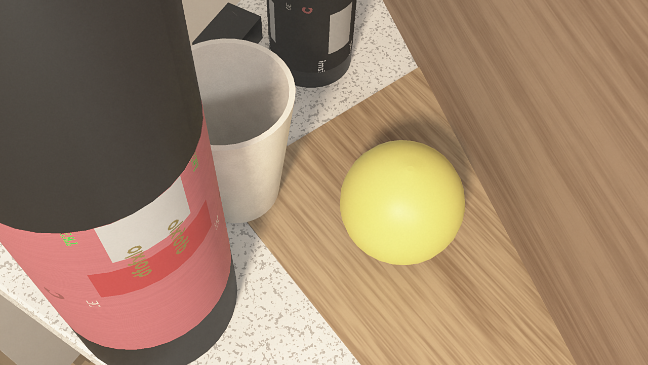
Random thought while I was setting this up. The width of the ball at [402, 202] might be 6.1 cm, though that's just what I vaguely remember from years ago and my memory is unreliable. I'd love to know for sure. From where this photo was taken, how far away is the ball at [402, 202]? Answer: 33.4 cm.
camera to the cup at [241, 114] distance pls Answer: 39 cm.
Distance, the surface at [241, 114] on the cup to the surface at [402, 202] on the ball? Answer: 11.3 cm.
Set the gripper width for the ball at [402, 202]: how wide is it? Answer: 6.3 cm.
